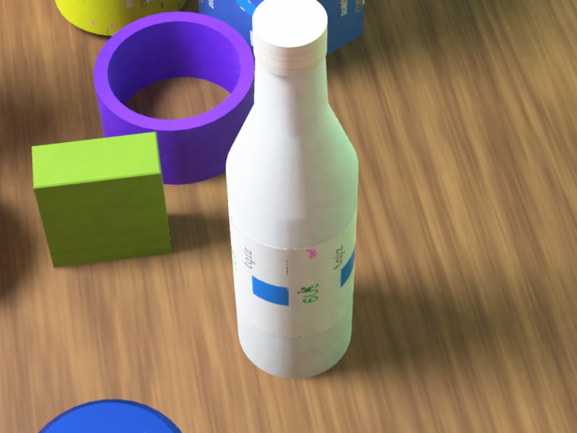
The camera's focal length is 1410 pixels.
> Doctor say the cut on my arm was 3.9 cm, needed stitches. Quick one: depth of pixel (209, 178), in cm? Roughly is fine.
81 cm.
